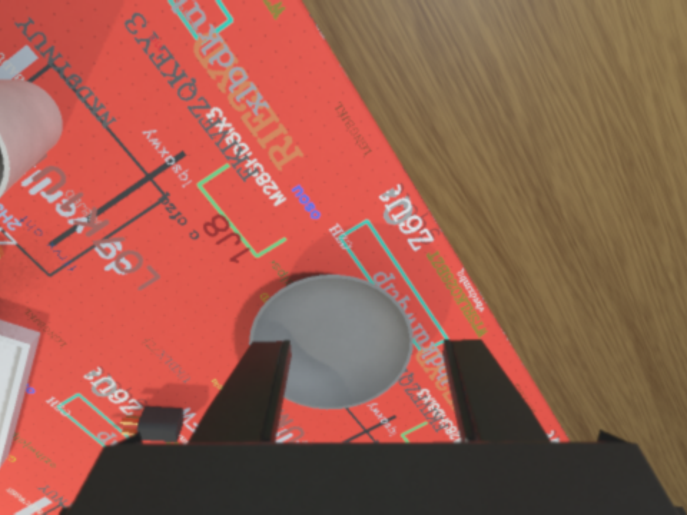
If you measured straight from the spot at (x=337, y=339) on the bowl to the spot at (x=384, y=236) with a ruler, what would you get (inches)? 4.3 inches.
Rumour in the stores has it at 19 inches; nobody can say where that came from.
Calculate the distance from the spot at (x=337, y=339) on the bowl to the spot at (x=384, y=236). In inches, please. 4.3 inches.
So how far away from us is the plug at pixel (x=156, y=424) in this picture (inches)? 19.3 inches.
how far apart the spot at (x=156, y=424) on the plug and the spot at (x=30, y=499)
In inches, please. 8 inches.
